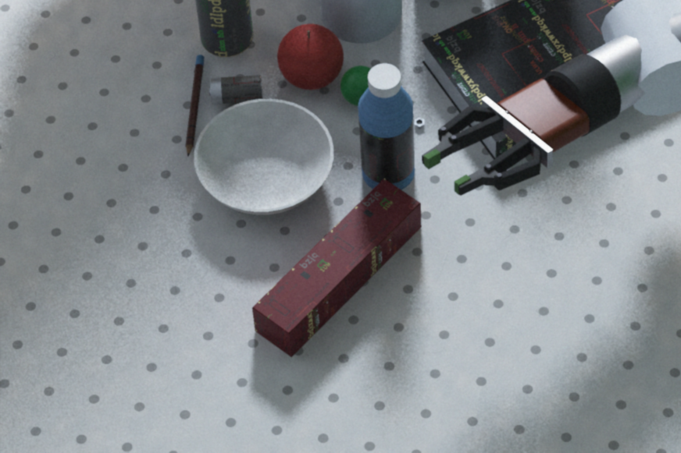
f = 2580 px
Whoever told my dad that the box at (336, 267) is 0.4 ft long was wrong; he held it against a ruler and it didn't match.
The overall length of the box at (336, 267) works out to 0.6 ft.
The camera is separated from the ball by 8.2 ft.
